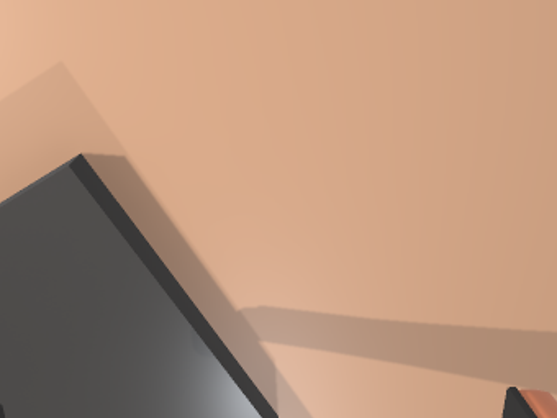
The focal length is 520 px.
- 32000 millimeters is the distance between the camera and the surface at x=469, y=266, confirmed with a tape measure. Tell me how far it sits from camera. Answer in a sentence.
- I think there's been a mix-up: it looks like 129 millimeters, not 32000 millimeters.
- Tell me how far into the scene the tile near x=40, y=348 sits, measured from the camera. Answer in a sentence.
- It's 120 millimeters away.
